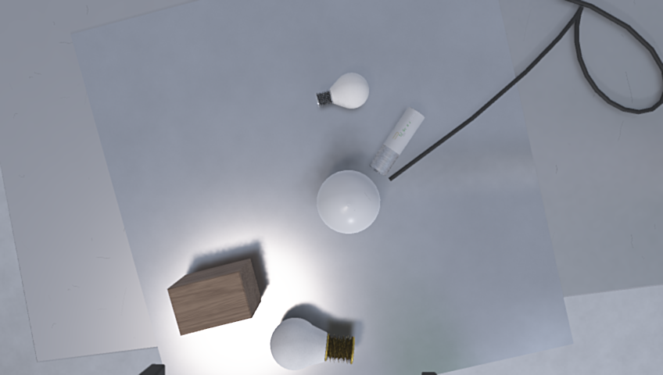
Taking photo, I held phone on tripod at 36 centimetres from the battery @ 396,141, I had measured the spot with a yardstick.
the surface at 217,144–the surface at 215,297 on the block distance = 11.6 centimetres
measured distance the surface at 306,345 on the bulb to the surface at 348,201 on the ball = 11 centimetres
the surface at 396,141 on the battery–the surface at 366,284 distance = 11.4 centimetres
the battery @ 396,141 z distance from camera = 36 centimetres
